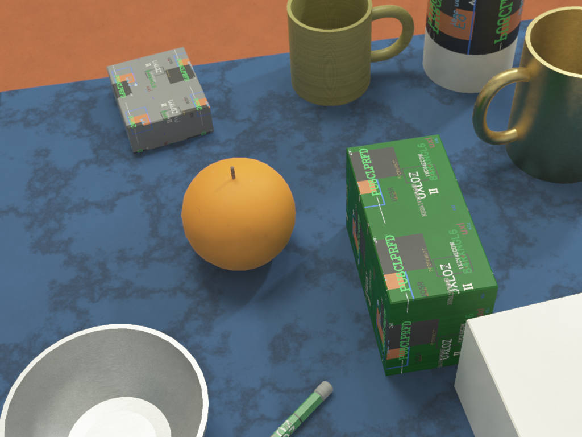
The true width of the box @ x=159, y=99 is 6.8 cm.
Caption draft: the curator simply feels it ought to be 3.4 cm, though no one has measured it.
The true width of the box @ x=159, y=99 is 6.8 cm.
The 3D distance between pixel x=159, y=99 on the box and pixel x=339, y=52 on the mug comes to 14.8 cm.
